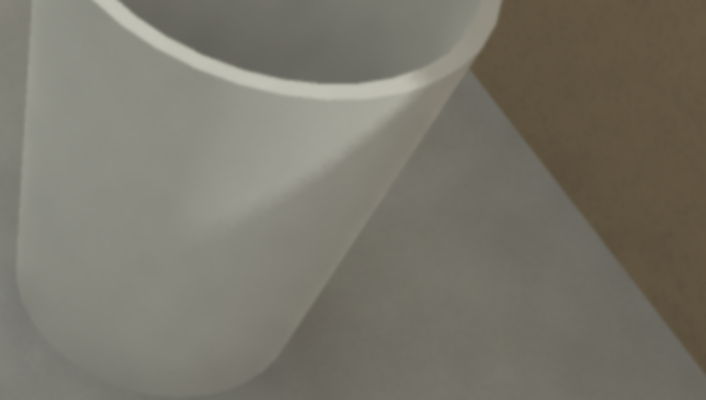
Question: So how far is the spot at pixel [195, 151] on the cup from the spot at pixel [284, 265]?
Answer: ~3.3 cm

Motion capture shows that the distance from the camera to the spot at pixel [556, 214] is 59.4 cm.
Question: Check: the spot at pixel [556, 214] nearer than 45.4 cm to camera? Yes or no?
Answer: no

